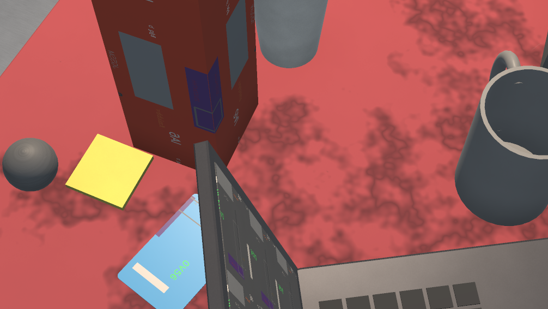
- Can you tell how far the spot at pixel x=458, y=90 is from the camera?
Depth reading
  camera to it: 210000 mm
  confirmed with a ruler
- That 210000 mm doesn't fit this picture. I'd estimate 713 mm.
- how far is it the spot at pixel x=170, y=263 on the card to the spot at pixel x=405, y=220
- Close to 176 mm.
